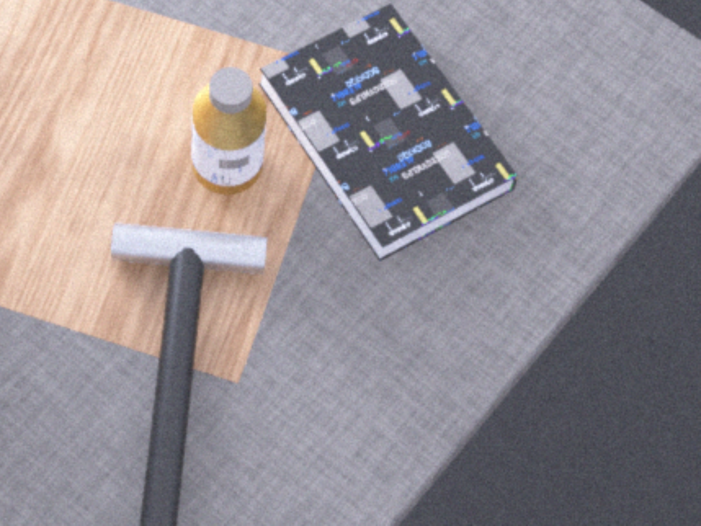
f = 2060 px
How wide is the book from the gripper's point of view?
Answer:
Approximately 0.12m.
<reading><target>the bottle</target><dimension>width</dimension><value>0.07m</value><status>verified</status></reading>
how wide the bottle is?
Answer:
0.07m.
